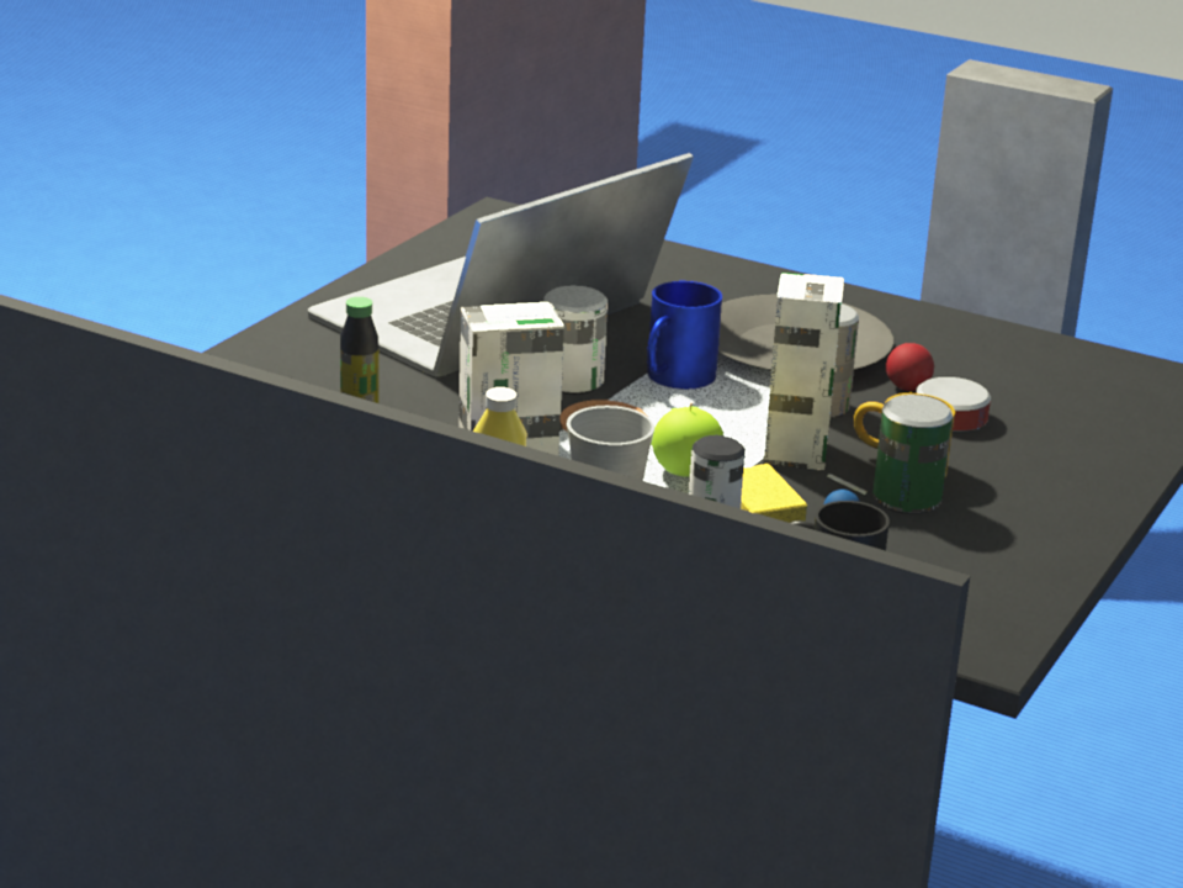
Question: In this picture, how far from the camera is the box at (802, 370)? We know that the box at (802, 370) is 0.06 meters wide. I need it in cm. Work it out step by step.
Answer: Physical size ≈ 6.0 cm, as given
Edge pixels: (771, 368), (833, 374)
Apparent size = √((833 - 771)² + (374 - 368)²) = 62 px
Focal length ≈ 2230 px
Distance = focal length · physical size / apparent size = 2230 · 6.0 / 62 = 215.8 cm
